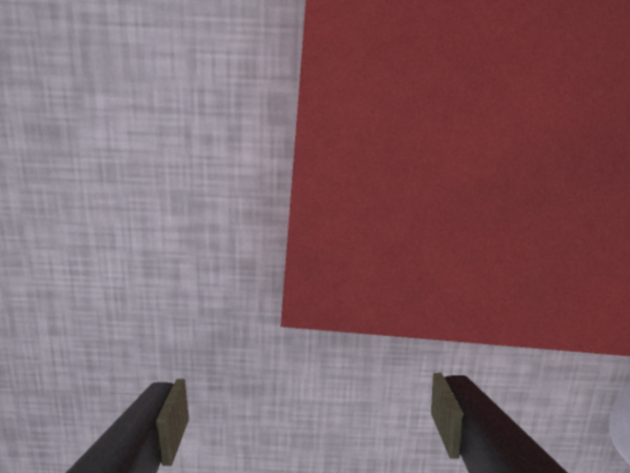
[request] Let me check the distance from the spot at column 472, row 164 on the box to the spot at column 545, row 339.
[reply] Straight line: 0.074 m.
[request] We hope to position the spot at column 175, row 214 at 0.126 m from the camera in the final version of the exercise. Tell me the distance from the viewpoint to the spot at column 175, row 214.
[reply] I'd say 0.186 m.
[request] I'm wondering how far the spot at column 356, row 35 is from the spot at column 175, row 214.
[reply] My estimate is 0.098 m.
